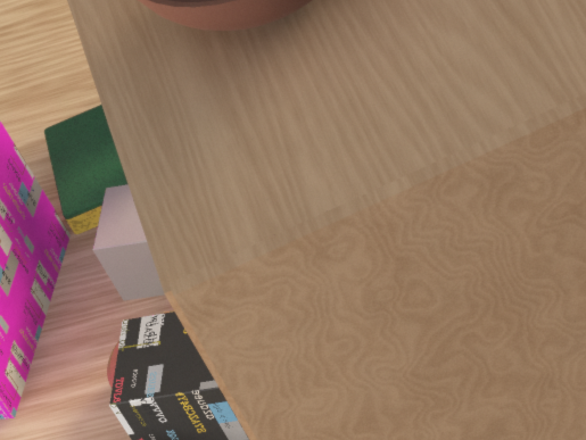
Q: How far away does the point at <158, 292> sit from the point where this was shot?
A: around 1694 mm
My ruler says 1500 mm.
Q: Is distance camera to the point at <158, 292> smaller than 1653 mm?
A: yes
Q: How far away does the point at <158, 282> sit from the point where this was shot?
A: around 1492 mm
